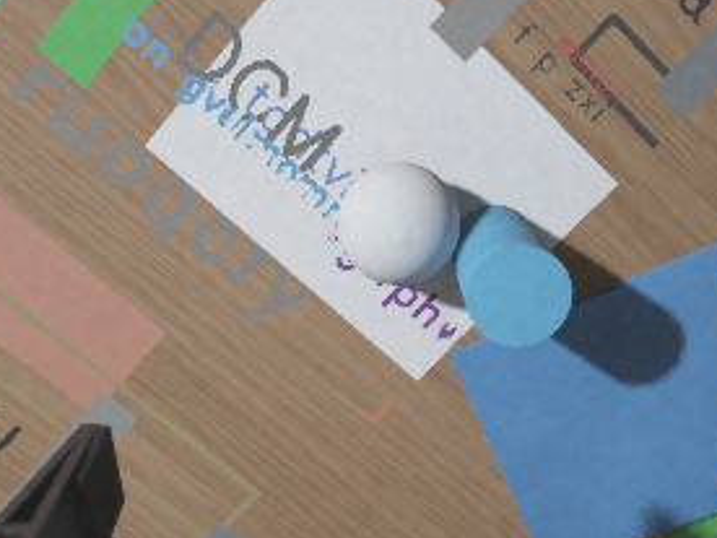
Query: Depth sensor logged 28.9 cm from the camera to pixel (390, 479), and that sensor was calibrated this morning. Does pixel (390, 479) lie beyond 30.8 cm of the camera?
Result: No.
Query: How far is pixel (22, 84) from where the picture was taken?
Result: Depth: 25.5 cm.
